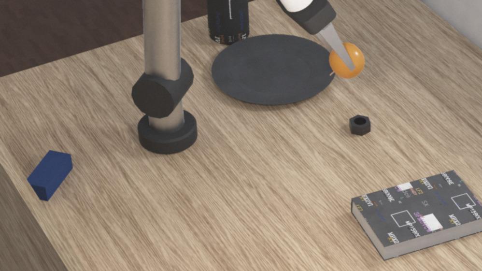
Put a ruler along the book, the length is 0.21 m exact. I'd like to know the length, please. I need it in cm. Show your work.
Physical size ≈ 21.0 cm, as given
There's nothing to calculate: the length is 21.0 cm.
